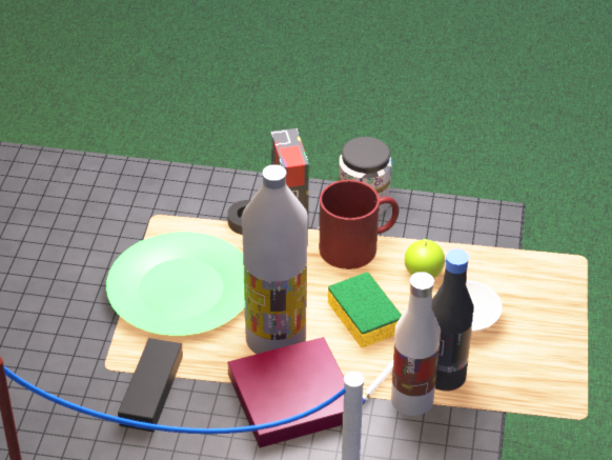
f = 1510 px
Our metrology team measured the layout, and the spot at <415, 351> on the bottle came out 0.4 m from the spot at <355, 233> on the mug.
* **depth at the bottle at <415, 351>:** 2.63 m
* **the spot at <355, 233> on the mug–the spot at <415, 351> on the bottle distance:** 0.4 m
